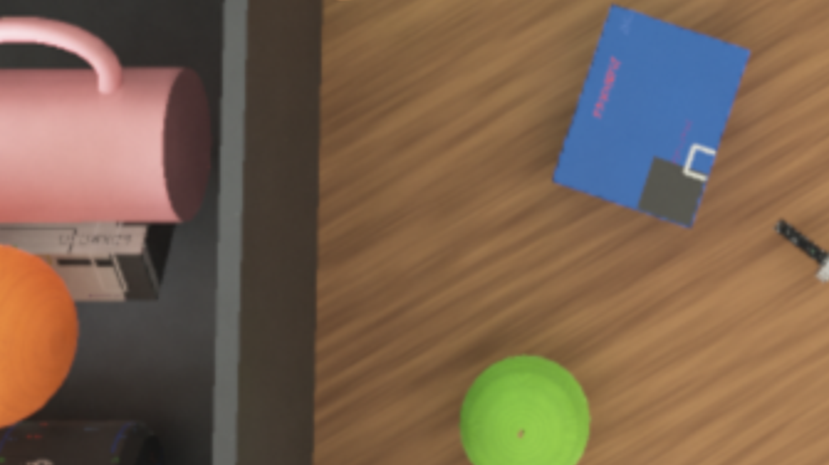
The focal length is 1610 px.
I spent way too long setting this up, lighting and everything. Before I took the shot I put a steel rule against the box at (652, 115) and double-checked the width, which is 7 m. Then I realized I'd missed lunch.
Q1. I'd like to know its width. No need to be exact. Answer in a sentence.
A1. It looks closer to 7 centimeters, so I'd double-check that 7 m.

